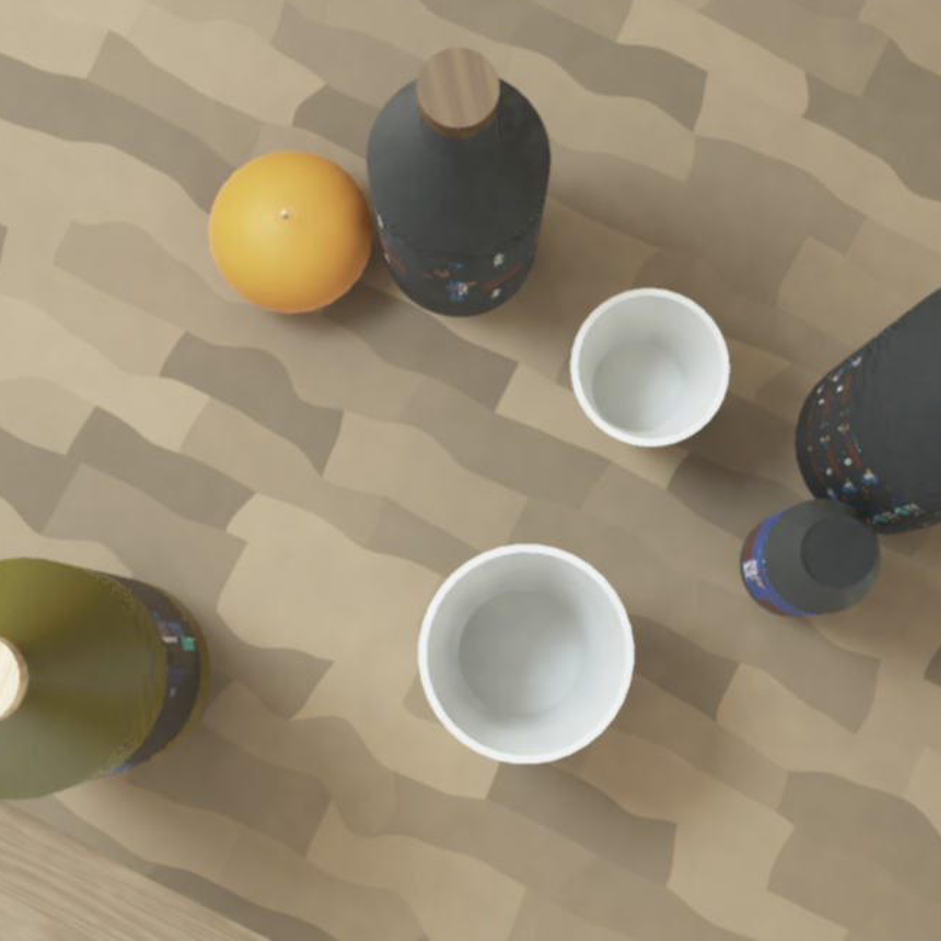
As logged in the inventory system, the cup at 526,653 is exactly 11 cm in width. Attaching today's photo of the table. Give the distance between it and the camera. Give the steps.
Physical size ≈ 11.0 cm (given)
Opposite edges: (420, 653), (631, 653)
Apparent size = 631 − 420 = 211 px
Focal length ≈ 2200 px
Depth = focal length × physical size / apparent size = 2200 × 11.0 / 211 = 114.7 cm
